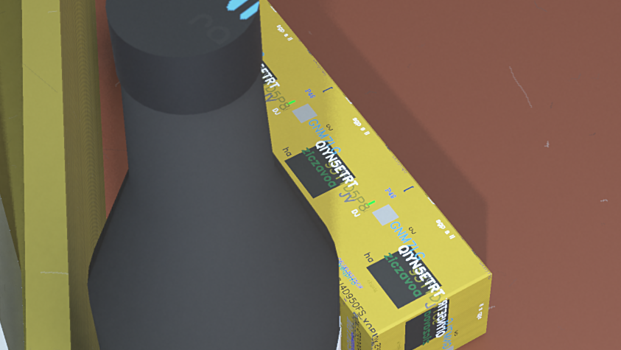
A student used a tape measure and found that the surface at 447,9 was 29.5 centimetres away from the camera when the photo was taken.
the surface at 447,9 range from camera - 29.5 centimetres.
